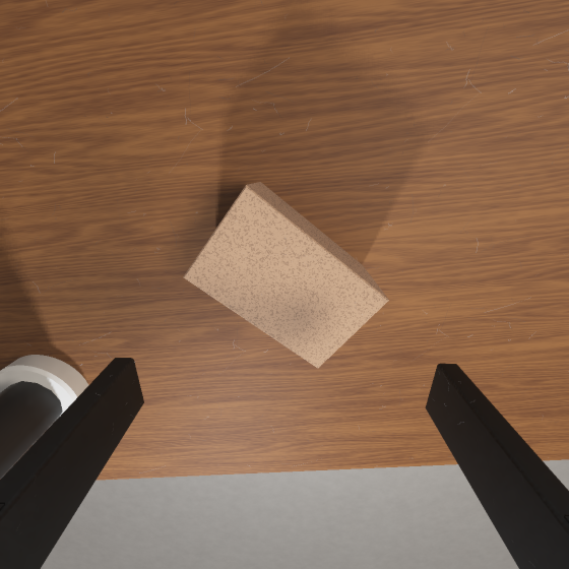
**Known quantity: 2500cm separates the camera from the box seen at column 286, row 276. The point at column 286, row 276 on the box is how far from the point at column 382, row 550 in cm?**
266.2cm.

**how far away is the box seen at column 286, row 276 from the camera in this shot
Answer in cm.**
2500cm can't be right. It looks like about 16.4cm.

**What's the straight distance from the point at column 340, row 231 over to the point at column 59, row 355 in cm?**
30.8cm.

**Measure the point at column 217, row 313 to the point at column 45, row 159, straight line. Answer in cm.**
18cm.

